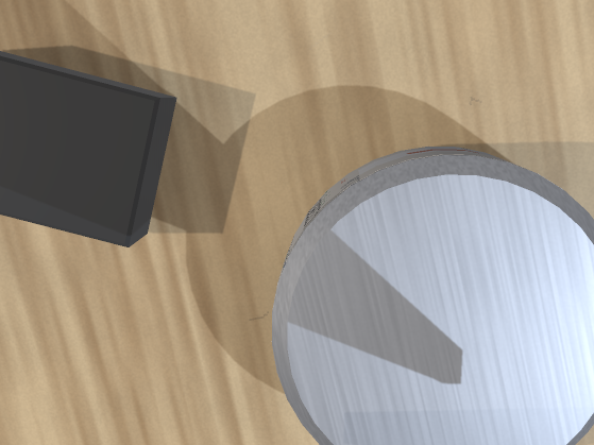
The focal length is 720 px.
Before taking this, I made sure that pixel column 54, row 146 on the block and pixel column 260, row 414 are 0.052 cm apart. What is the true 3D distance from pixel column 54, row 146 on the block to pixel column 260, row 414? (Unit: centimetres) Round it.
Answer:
It looks closer to 9 cm, so I'd double-check that 0.052 cm.
